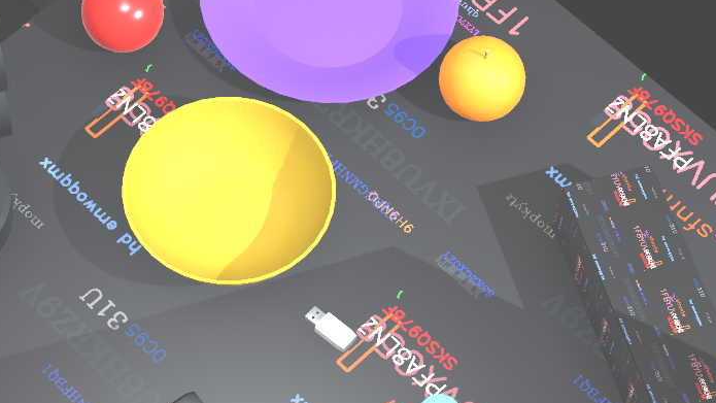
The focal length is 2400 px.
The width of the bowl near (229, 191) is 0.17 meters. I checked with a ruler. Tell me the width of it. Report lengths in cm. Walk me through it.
Physical size ~ 17.0 cm, as given
So the width is 17.0 cm.
